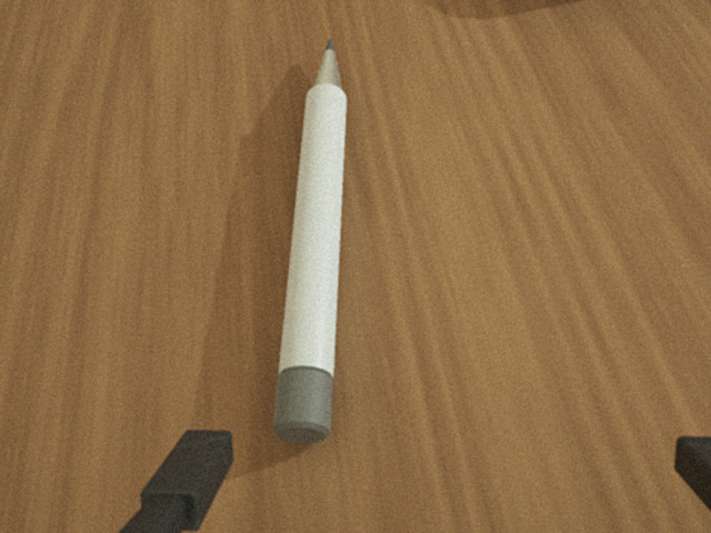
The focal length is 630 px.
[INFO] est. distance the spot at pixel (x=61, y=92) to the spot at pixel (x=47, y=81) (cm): 1.2
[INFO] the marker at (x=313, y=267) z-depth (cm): 16.4
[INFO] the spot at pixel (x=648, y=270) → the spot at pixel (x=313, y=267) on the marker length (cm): 8.5
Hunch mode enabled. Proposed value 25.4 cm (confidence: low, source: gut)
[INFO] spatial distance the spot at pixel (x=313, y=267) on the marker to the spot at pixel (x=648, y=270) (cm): 8.5
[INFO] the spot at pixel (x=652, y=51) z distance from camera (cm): 20.6
